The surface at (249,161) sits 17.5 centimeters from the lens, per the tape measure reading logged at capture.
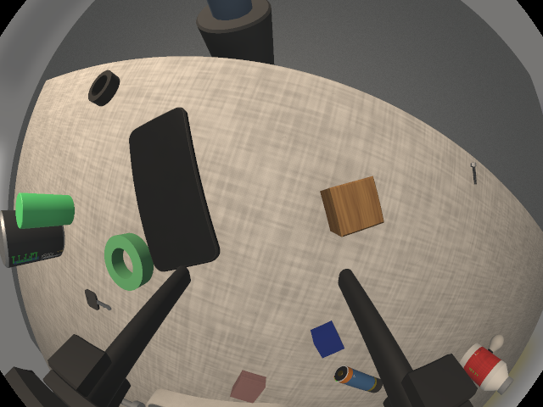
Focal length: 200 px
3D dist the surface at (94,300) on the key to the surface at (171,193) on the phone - 22 centimeters
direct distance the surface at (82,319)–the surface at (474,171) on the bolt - 63.6 centimeters
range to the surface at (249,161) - 17.5 centimeters
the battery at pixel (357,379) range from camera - 14.8 centimeters
